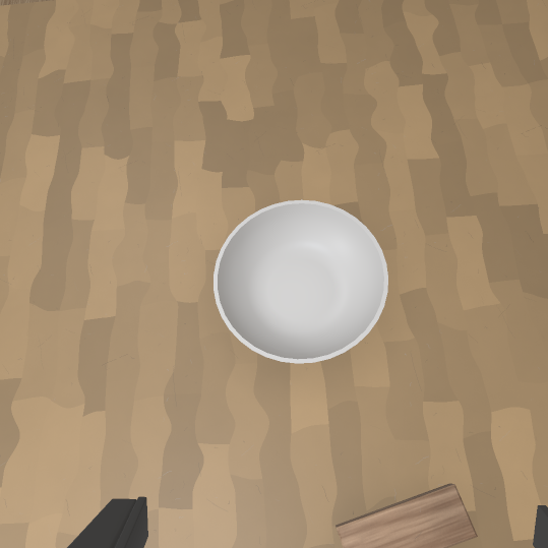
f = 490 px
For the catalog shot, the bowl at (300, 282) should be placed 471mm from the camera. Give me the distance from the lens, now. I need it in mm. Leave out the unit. 383
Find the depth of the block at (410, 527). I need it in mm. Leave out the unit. 305
